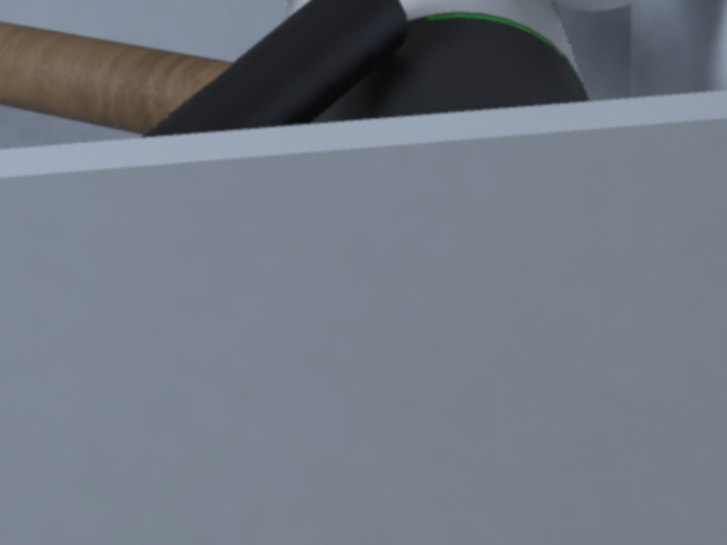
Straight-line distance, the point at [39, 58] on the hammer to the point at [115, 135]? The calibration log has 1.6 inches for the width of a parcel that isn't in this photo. 8.9 inches
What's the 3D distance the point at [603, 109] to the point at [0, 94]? 9.9 inches
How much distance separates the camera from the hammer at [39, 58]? 27.9 inches
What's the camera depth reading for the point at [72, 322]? 21 inches
